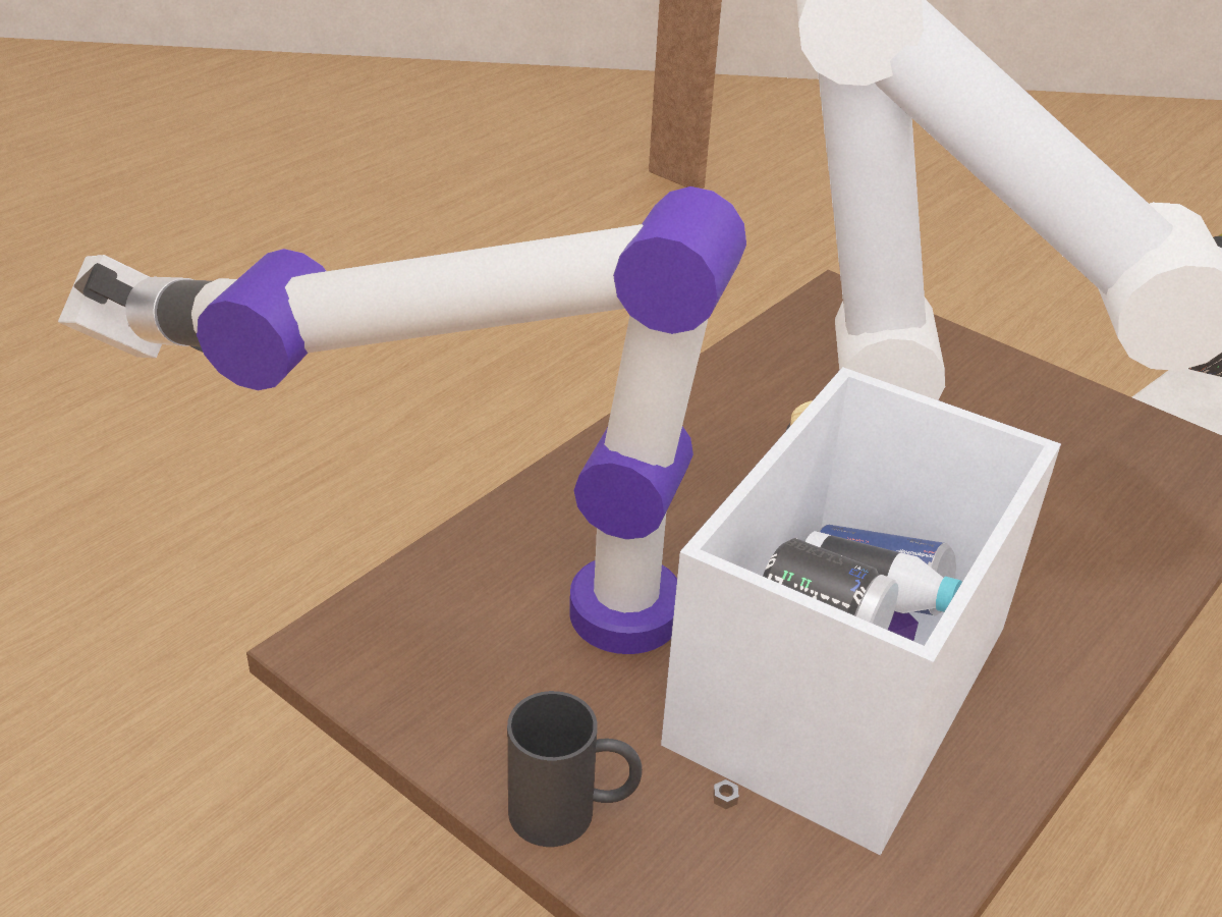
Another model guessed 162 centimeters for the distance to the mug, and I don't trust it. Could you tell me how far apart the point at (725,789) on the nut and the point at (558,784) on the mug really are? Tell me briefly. Looks like 16.5 centimeters.
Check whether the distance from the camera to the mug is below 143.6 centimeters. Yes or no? Yes.
